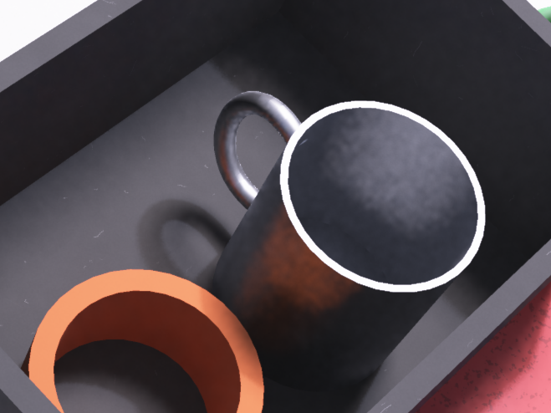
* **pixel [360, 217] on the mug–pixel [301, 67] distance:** 9.7 cm.
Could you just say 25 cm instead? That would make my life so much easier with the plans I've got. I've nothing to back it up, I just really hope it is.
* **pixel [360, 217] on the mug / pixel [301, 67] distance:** 9.7 cm.
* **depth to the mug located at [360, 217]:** 76.5 cm.
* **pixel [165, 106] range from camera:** 78.7 cm.
